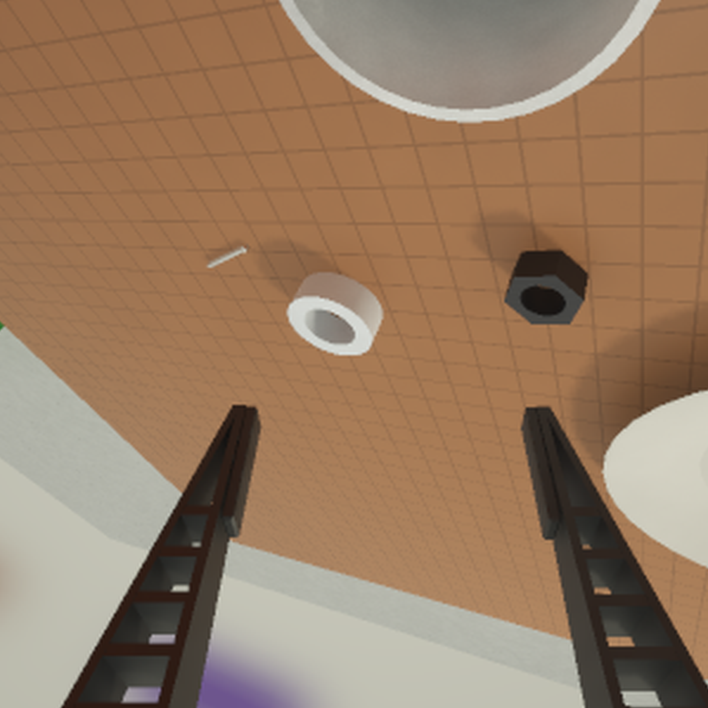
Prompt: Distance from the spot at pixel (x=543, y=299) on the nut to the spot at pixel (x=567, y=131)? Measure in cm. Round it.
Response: 9

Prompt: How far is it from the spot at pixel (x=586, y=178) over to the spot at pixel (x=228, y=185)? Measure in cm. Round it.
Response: 18

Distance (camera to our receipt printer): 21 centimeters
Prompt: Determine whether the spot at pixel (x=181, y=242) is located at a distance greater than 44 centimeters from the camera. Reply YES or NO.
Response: NO

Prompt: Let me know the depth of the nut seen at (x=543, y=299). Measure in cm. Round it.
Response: 29

